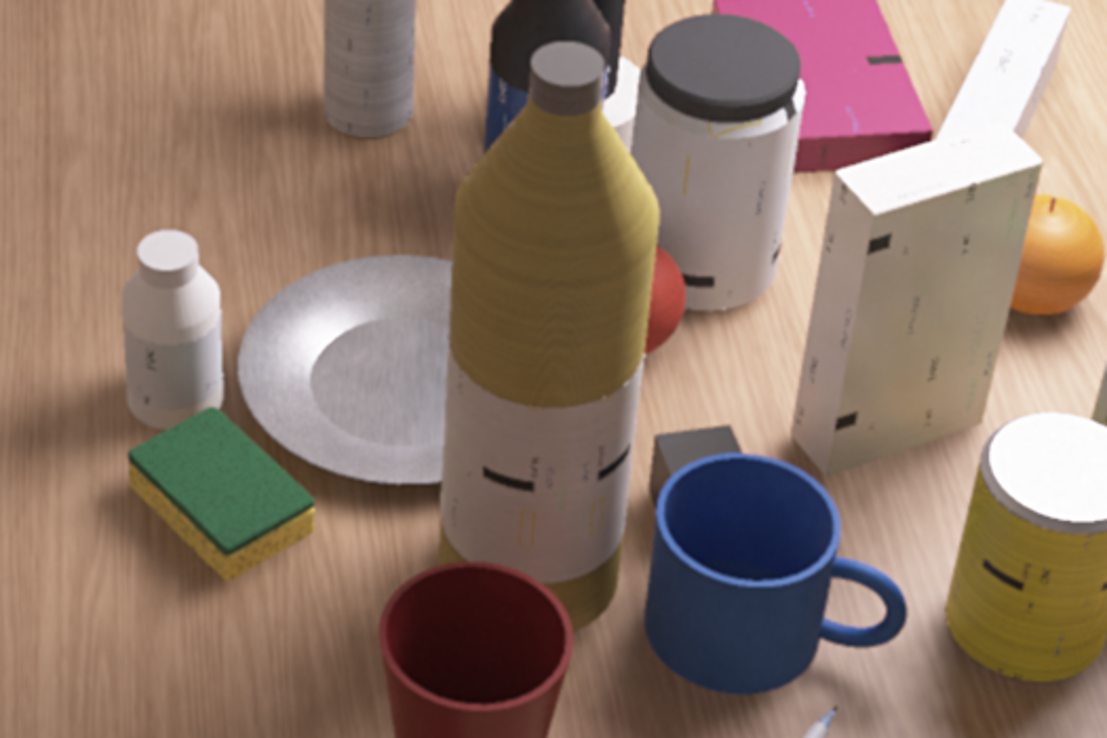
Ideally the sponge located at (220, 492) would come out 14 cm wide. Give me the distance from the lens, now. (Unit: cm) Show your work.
Real size ~ 6.0 cm
Edges: (179, 533), (261, 451)
Size in the image = sqrt((261 - 179)**2 + (533 - 451)**2) = 116 px
Focal length ~ 2620 px
Depth = focal length * real size / size in the image = 2620 * 6.0 / 116 = 135.5 cm
